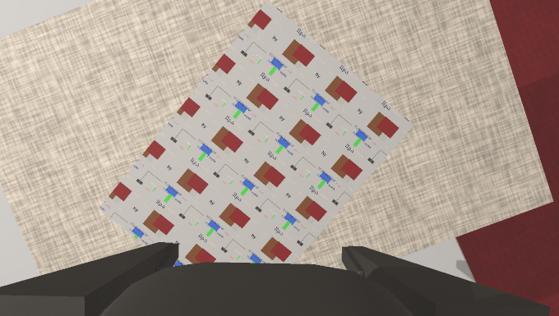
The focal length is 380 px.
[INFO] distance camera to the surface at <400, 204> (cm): 43.1
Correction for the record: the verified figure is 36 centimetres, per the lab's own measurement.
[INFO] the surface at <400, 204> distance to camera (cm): 36
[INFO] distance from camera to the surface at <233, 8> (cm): 33.6
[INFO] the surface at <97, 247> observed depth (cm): 34.7
